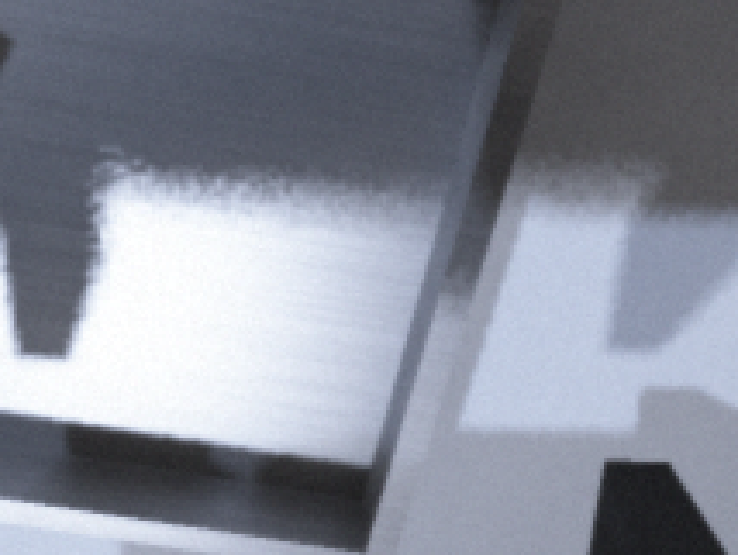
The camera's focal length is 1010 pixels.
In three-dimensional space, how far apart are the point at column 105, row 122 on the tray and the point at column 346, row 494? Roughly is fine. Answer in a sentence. The distance is about 6 cm.
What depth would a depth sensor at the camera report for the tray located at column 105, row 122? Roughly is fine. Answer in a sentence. I'd say 11 cm.
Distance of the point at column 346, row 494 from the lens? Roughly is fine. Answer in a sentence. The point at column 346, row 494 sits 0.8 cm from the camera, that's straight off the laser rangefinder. That 0.8 cm doesn't fit this picture. I'd estimate 14 cm.
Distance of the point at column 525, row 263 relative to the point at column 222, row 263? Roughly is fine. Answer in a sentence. It's about 4 cm.
